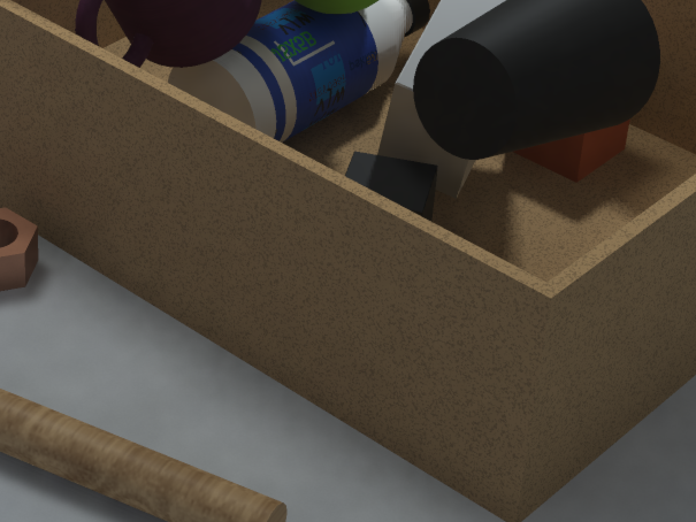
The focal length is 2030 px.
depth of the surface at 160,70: 1117 mm.
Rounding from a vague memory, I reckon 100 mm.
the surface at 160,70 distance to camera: 1117 mm.
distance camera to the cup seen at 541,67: 867 mm.
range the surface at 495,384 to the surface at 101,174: 226 mm.
